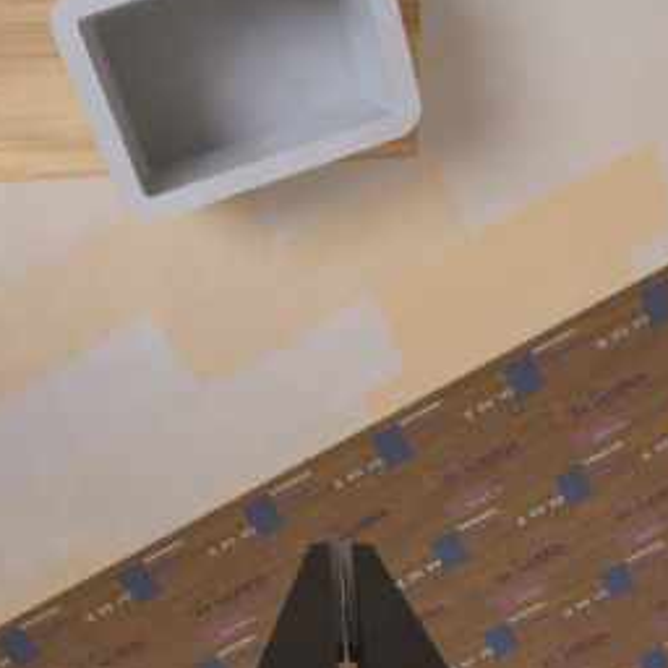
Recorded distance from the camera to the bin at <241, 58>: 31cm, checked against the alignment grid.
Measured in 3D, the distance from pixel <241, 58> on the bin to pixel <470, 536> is 98cm.
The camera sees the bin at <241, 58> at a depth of 31cm.
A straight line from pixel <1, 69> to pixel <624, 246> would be 26cm long.
